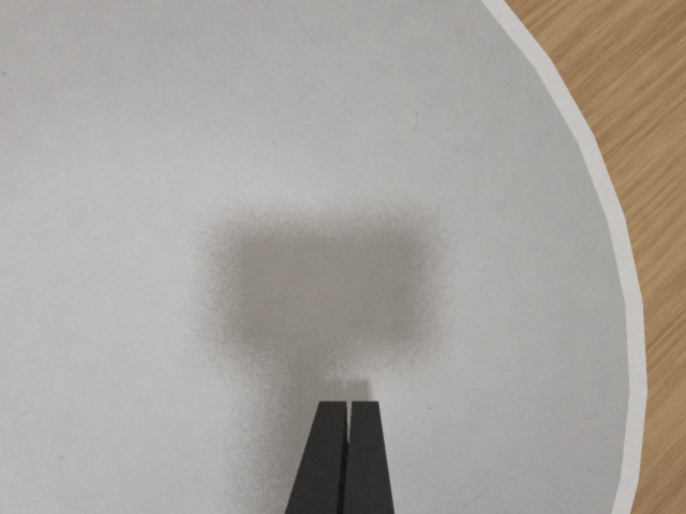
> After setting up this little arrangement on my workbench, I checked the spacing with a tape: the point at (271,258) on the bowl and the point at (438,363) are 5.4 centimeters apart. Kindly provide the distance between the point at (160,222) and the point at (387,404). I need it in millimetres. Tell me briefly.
It comes to 79 mm.
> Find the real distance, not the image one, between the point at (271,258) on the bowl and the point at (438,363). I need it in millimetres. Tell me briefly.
From what you told me, 54 mm.
